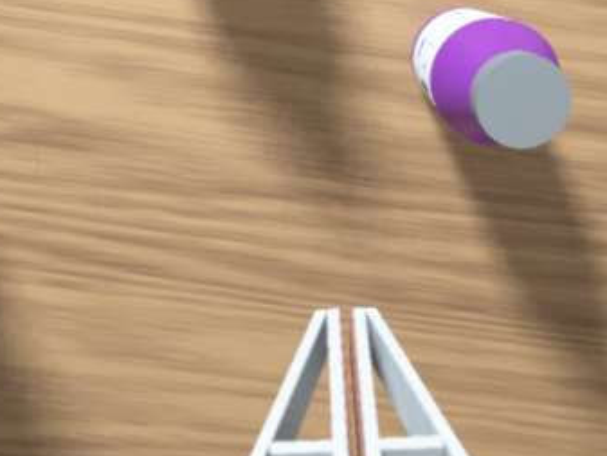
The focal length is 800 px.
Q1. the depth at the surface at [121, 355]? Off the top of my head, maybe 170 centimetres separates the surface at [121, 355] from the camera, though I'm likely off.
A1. Around 44.7 centimetres.

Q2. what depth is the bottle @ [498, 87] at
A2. Around 24.8 centimetres.

